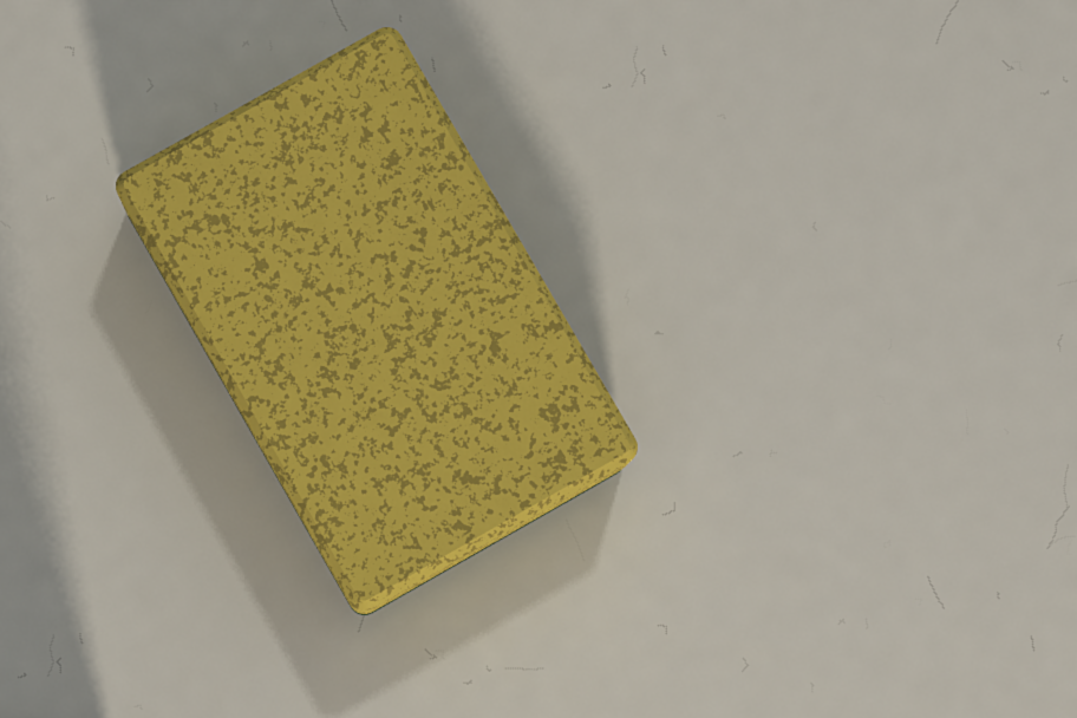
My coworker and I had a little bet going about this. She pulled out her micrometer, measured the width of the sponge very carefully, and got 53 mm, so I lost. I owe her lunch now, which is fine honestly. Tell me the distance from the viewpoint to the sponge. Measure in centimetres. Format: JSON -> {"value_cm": 41.1}
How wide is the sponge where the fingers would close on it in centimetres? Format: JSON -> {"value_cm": 5.3}
